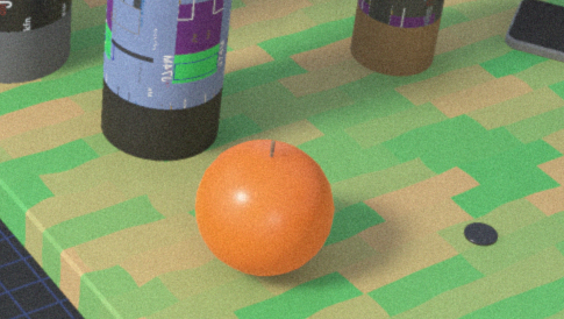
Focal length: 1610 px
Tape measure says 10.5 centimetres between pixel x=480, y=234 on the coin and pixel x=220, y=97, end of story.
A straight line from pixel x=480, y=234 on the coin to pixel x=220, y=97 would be 10.5 centimetres long.
